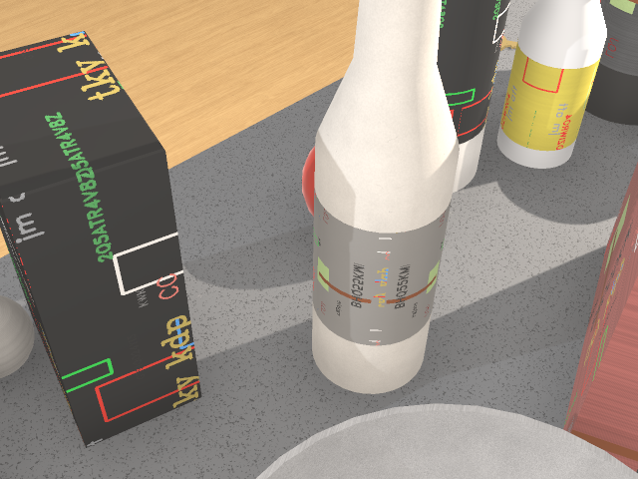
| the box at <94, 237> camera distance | 31.5cm. |
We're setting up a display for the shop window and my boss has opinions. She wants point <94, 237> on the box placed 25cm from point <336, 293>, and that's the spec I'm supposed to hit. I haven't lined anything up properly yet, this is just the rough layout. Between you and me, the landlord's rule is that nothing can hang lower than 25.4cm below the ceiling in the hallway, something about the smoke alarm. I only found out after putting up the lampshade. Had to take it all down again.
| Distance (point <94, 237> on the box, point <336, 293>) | 11.6cm. |
